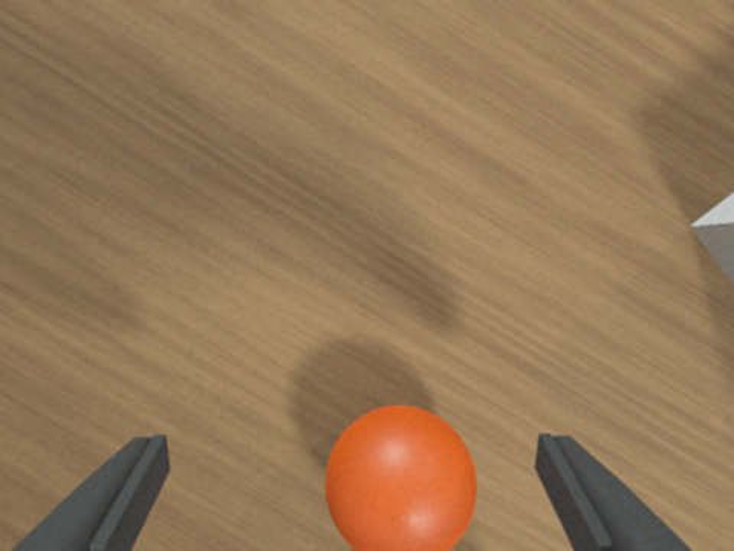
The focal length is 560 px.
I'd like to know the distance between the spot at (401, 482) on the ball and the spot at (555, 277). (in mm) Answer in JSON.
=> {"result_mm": 67}
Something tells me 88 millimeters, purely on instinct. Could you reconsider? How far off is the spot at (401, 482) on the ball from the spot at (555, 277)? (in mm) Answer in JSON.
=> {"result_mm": 67}
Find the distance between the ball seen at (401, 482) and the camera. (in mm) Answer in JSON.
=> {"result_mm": 113}
